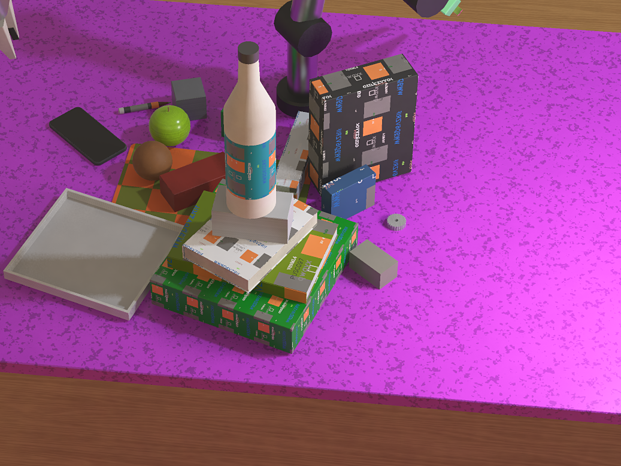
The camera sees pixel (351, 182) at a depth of 2.81 m.
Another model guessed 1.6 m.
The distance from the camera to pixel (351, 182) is 2.81 m.
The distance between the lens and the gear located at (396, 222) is 2.84 m.
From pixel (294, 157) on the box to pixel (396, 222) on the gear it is 0.21 m.
